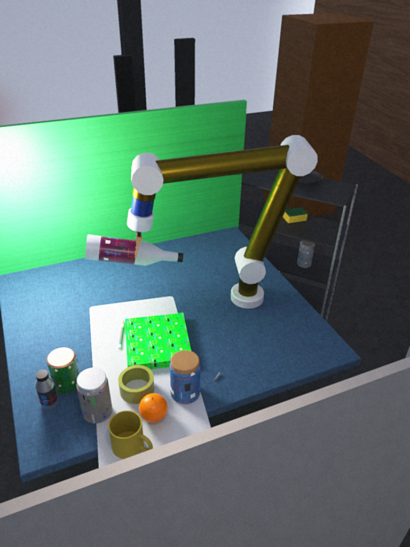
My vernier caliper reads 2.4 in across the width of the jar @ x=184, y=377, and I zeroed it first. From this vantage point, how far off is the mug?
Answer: 37 in.
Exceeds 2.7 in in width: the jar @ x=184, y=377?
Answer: No.
